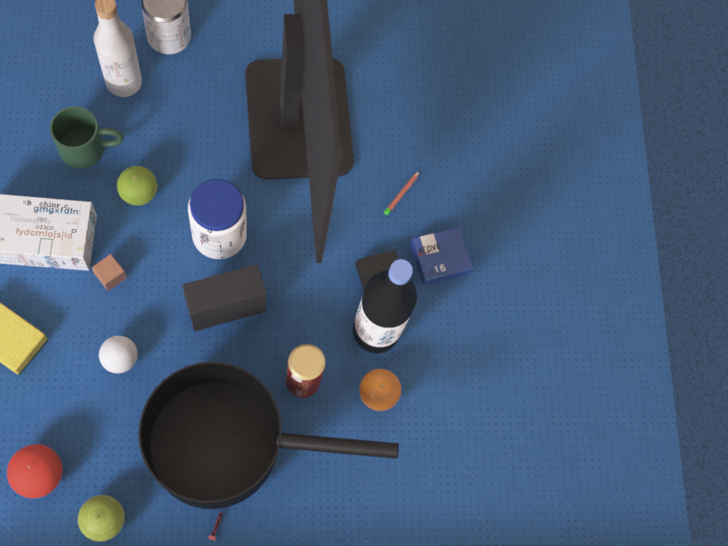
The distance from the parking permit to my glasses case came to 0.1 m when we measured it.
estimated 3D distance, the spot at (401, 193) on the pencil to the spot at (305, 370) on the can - 0.4 m
